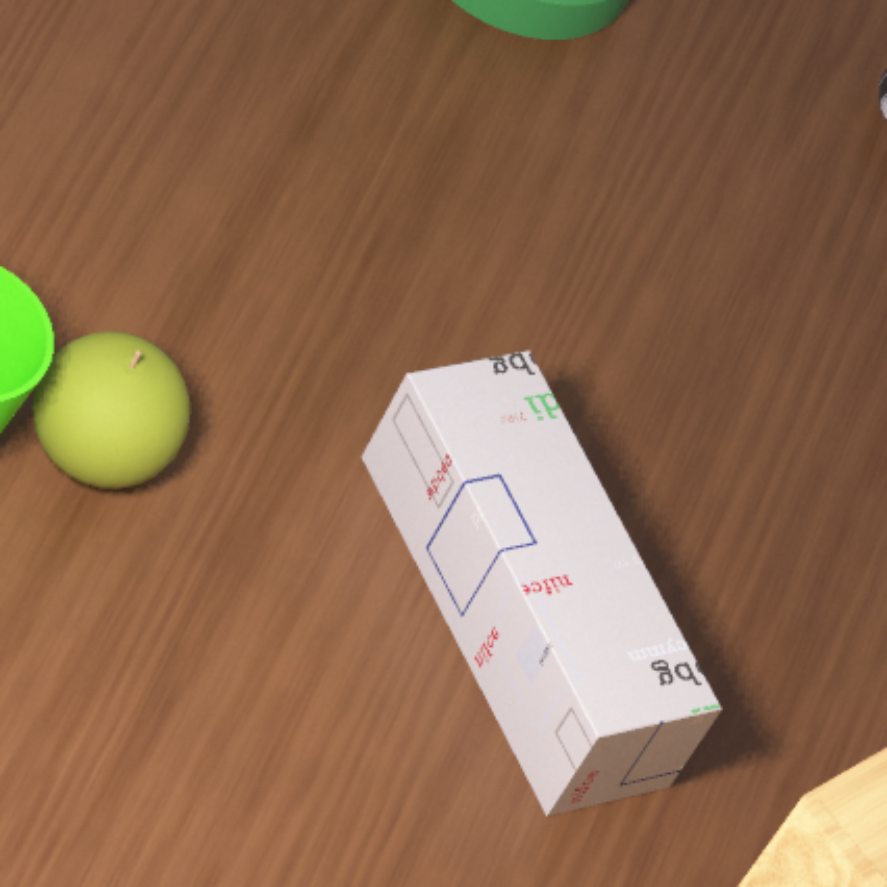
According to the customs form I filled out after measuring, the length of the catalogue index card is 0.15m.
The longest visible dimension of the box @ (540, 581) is 0.2m.
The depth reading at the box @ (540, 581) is 2.4m.
